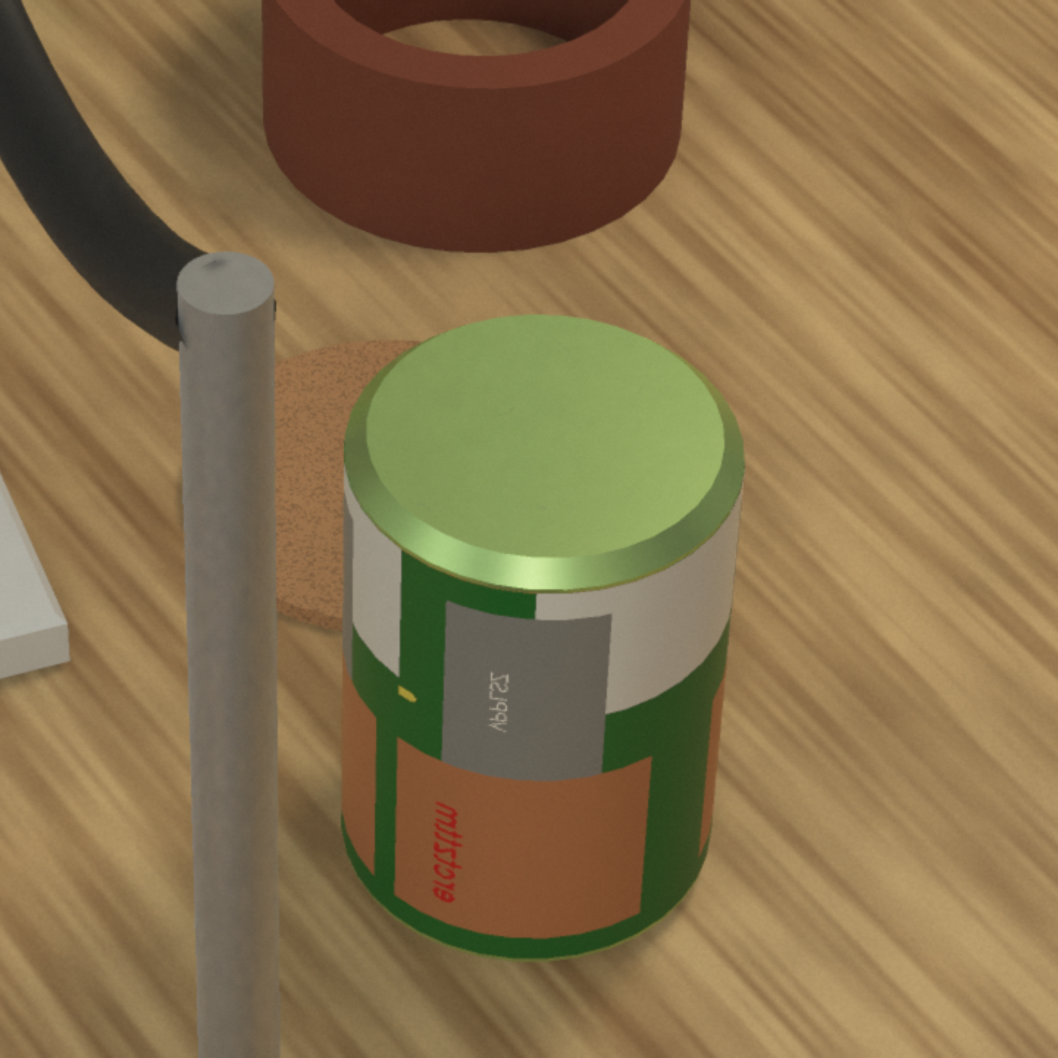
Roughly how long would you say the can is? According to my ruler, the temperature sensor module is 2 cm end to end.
About 12.6 cm
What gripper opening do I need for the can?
About 7.2 cm
